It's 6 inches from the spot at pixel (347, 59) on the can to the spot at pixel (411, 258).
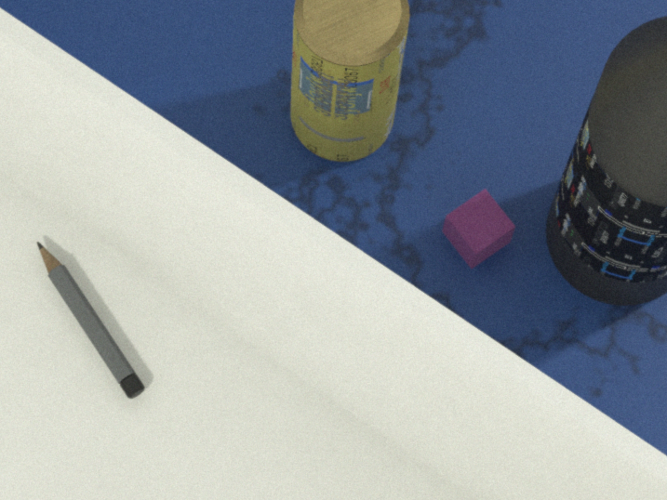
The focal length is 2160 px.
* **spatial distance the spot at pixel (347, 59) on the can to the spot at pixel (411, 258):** 6 inches.
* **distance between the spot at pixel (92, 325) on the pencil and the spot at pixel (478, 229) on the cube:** 8 inches.
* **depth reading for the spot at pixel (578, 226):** 42 inches.
